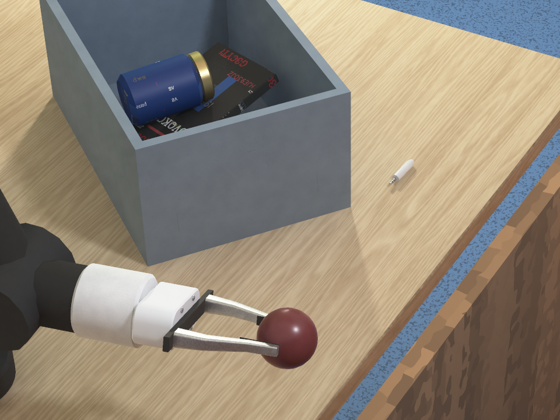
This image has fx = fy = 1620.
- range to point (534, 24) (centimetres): 356
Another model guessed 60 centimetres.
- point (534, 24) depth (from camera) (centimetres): 356
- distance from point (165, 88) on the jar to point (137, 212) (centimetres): 17
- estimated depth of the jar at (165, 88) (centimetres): 193
